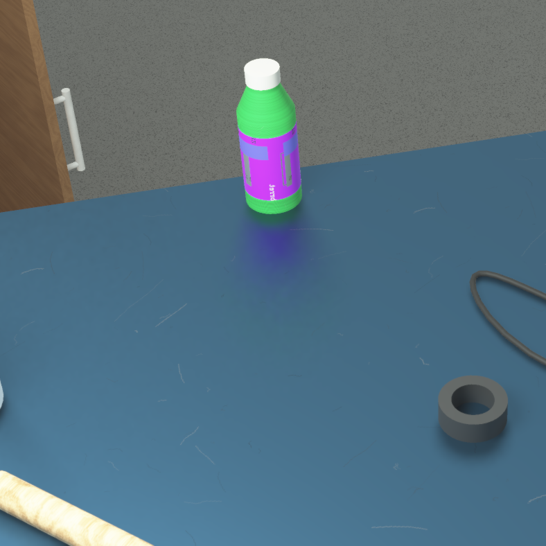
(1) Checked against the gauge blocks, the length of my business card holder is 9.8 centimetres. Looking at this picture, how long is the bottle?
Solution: It's about 14.1 centimetres long.
